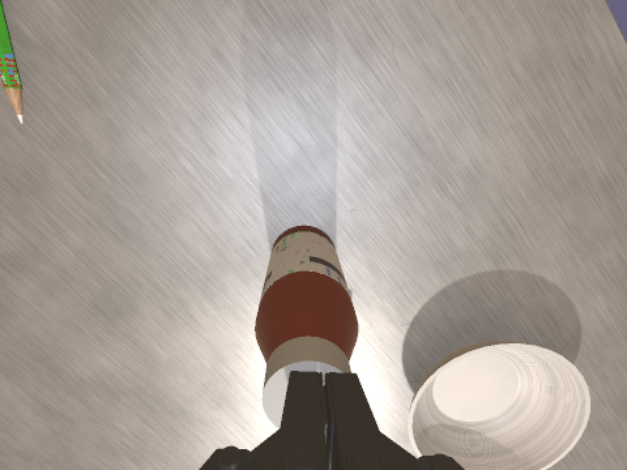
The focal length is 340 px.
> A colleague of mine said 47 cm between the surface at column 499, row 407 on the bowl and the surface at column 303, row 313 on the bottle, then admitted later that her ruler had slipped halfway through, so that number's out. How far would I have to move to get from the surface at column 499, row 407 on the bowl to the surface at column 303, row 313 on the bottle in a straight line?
23 cm
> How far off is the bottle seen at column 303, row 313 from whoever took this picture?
12.6 cm
